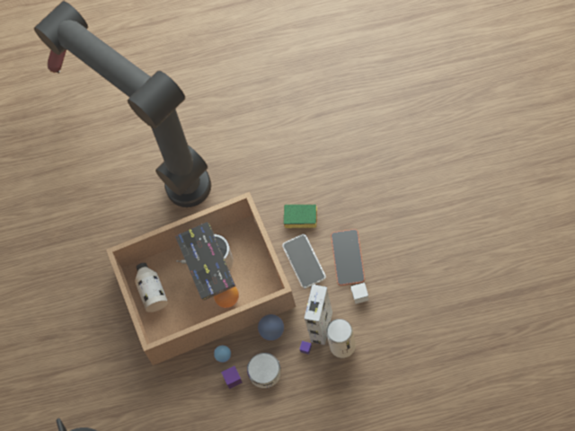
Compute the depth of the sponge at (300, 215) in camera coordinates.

Approx. 3.9 m.

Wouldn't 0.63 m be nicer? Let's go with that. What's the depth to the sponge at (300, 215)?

Approx. 3.9 m.

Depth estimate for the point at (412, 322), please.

Approx. 3.79 m.

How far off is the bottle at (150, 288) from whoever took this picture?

Approx. 3.83 m.

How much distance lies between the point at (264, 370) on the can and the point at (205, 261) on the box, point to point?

Approx. 0.32 m.

